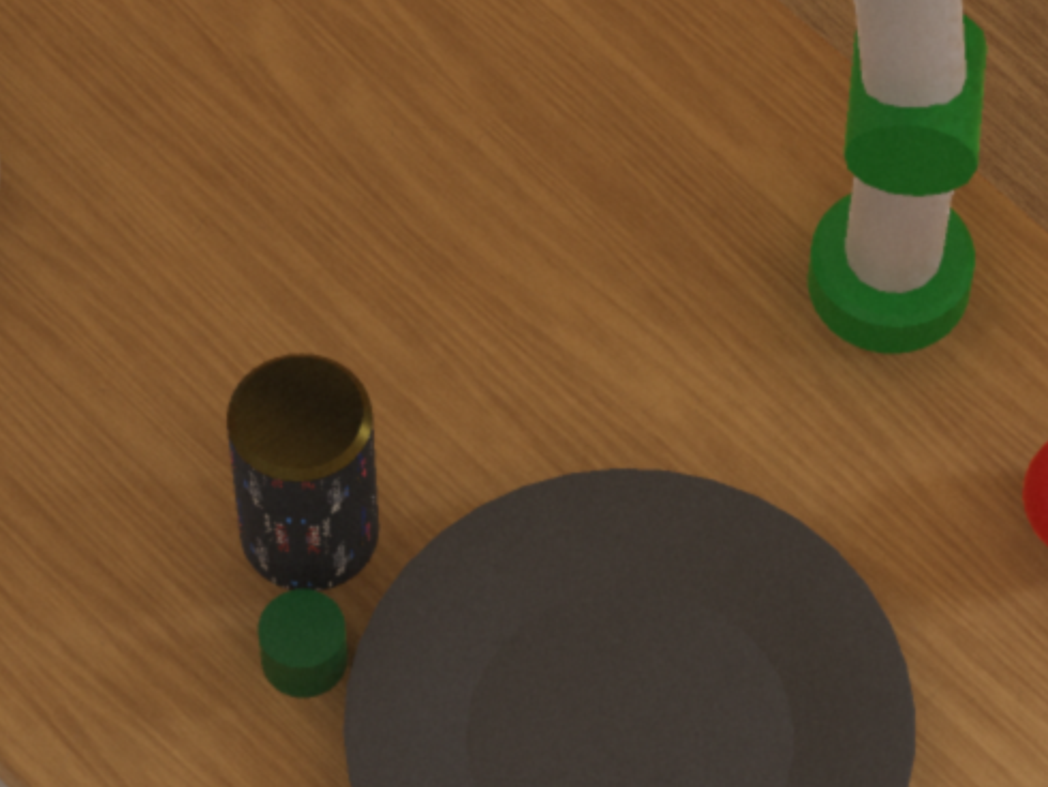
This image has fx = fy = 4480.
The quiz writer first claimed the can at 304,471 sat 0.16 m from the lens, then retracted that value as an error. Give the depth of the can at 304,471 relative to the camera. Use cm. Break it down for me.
Physical span: about 6.4 cm
Opposite edges: (234, 476), (375, 468)
Span in the image = sqrt((375 - 234)^2 + (476 - 468)^2) = 141 px
Depth = focal length * physical span / span in the image = 4480 * 6.4 / 141 = 203.3 cm
